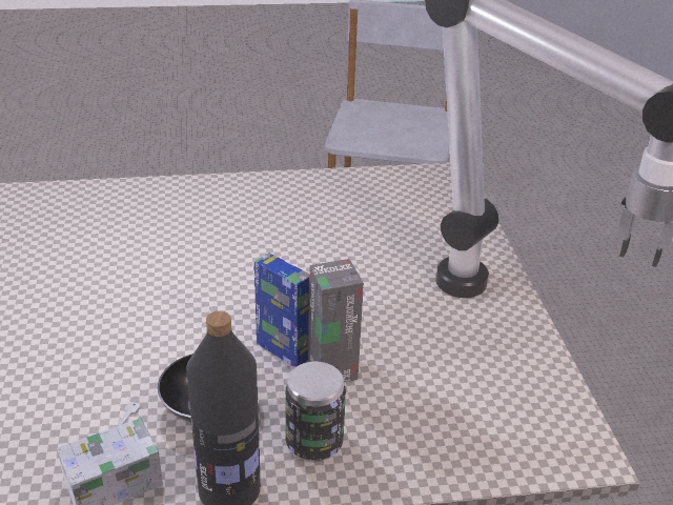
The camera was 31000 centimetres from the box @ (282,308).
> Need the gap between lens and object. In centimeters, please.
Roughly 136.8 centimetres. The 31000 centimetres figure must have the wrong number or unit.
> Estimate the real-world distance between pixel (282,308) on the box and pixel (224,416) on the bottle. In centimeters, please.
~32.6 centimetres
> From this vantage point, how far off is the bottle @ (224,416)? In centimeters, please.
~106.7 centimetres
